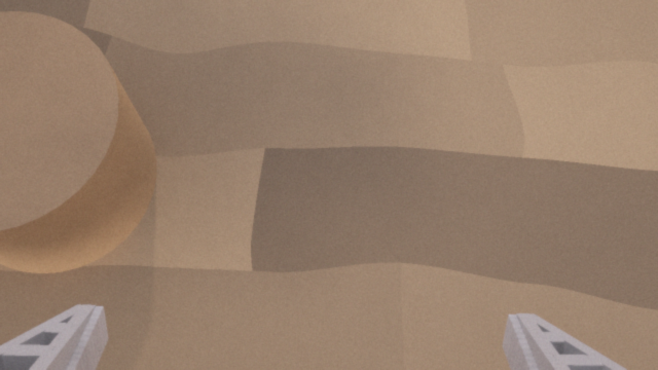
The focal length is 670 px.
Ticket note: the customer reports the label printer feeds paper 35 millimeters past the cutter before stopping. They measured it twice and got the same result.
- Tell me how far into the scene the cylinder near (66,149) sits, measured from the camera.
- 143 millimeters
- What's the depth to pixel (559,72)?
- 193 millimeters
